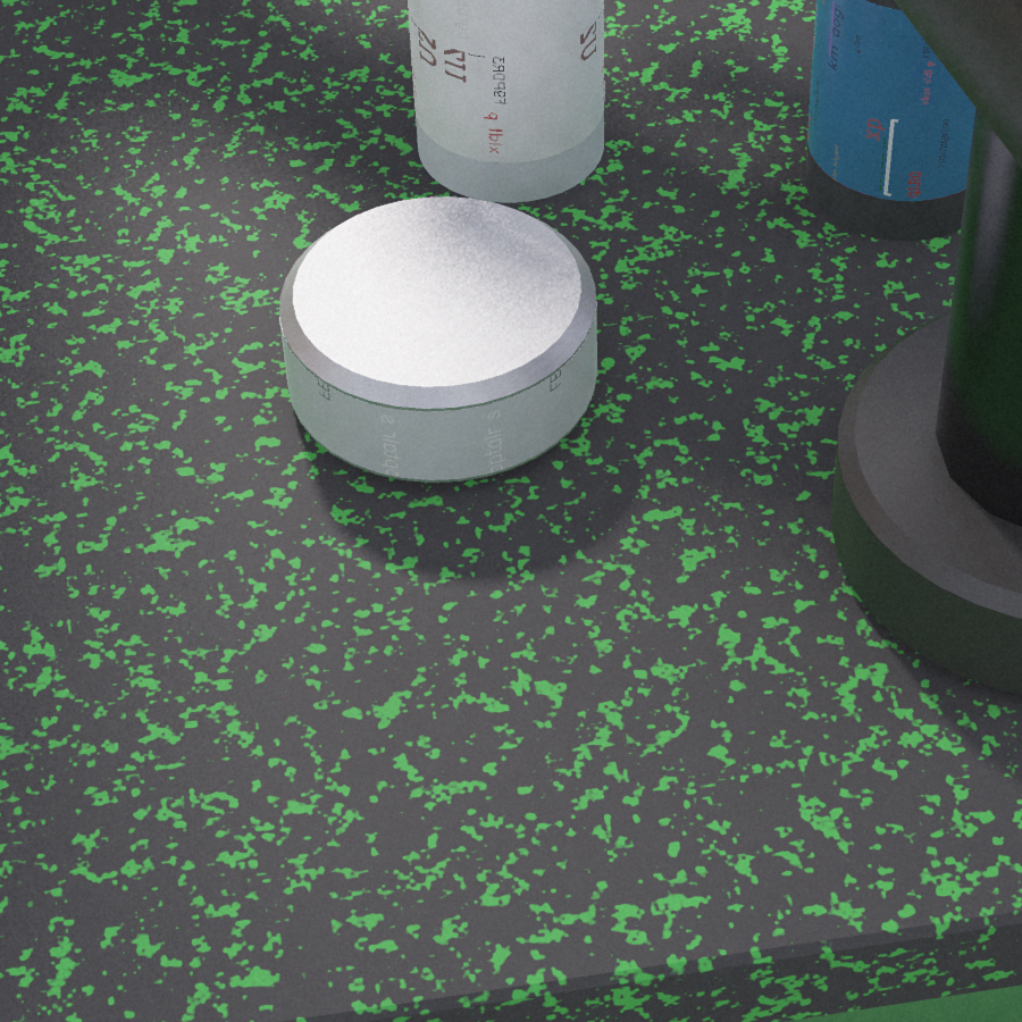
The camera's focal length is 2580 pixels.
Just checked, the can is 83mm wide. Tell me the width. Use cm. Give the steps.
Actual span ≈ 8.3 cm, as given
There's nothing to calculate: the width is 8.3 cm.
